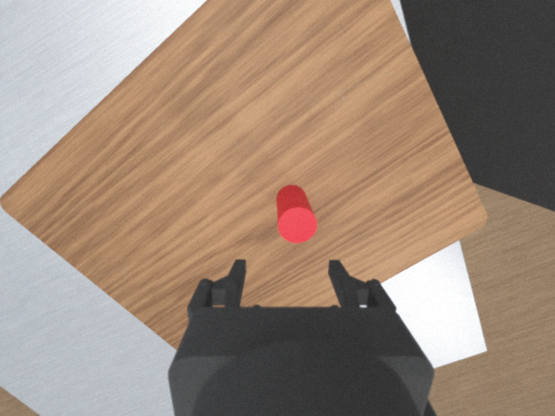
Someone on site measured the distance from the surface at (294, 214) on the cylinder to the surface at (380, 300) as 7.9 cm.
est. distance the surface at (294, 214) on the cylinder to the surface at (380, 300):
7.9 cm.
